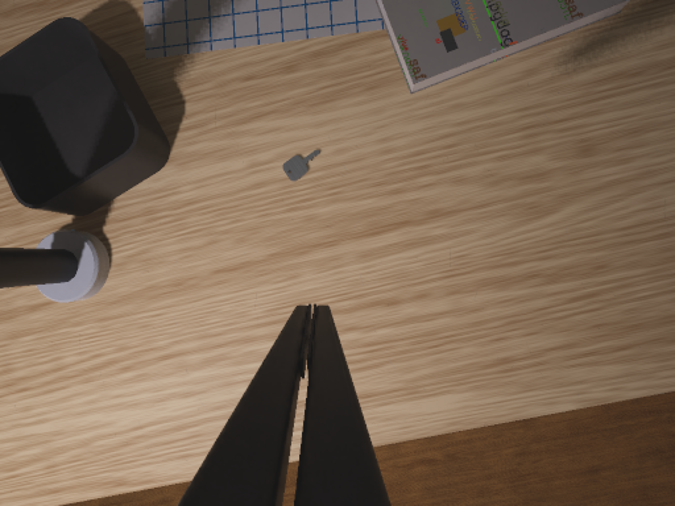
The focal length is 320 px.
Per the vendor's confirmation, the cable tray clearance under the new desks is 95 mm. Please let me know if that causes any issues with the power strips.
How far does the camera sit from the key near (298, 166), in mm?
Somewhere near 389 mm.

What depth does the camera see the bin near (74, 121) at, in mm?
Roughly 417 mm from the viewpoint.

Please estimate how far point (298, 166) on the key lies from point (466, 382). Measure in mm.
Roughly 319 mm in a straight line.

